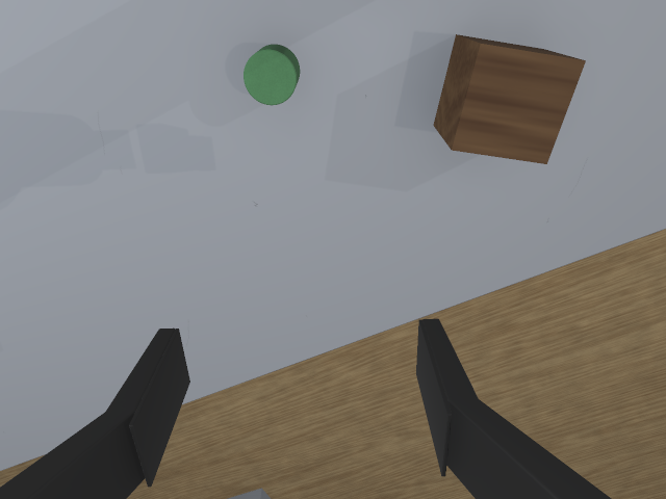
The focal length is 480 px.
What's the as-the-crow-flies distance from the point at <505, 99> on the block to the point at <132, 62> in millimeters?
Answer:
197 mm
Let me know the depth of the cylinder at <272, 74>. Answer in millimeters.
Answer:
239 mm
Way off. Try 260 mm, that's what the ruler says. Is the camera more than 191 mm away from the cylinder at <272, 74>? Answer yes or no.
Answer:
yes
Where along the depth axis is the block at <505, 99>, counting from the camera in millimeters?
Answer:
243 mm
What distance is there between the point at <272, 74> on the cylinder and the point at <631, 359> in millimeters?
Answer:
1702 mm
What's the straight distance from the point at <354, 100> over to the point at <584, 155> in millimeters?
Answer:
155 mm
